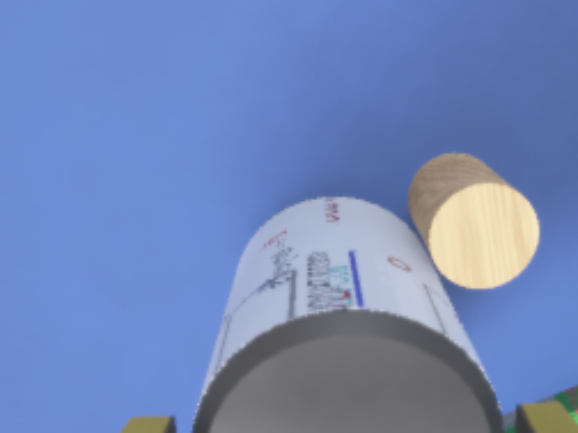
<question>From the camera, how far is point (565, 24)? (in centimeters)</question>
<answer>~23.2cm</answer>
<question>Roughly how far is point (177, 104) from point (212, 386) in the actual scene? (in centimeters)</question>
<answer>~12cm</answer>
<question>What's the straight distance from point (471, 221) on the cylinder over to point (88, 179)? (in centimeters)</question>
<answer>~13.5cm</answer>
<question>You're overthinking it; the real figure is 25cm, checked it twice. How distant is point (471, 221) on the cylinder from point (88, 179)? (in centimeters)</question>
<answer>25cm</answer>
